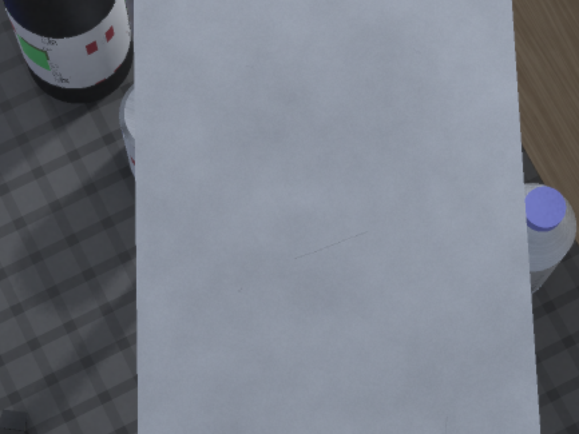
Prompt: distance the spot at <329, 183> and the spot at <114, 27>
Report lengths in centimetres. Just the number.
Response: 59.8

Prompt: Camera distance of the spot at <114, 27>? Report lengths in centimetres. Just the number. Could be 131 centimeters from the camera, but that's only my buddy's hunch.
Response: 133

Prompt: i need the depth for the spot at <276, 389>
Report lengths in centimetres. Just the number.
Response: 74.2

